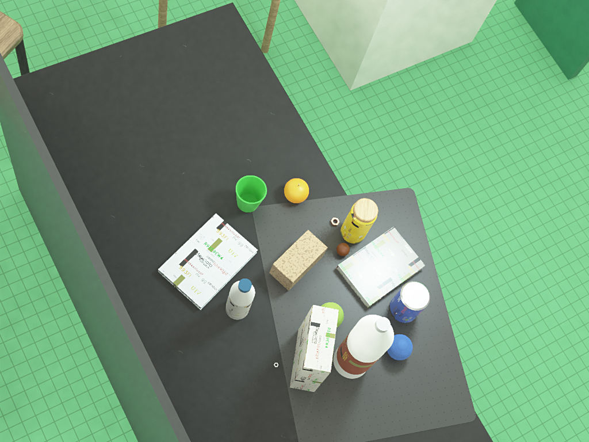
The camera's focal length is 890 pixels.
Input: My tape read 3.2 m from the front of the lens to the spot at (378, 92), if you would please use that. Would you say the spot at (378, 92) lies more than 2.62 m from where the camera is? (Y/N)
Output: Y
